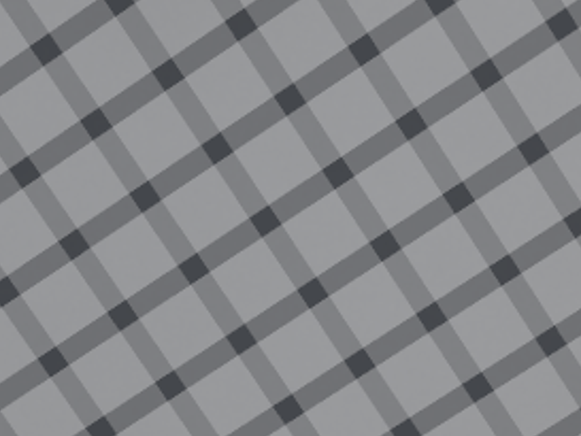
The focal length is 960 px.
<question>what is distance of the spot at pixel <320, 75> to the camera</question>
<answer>The spot at pixel <320, 75> sits about 12.1 centimetres away.</answer>
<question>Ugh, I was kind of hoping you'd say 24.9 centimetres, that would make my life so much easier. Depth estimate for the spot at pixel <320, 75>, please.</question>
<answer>About 12.1 centimetres.</answer>
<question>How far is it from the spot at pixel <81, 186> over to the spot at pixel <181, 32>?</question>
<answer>Roughly 2.3 centimetres in a straight line.</answer>
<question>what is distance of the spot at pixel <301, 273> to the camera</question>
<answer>I'd say 12.2 centimetres.</answer>
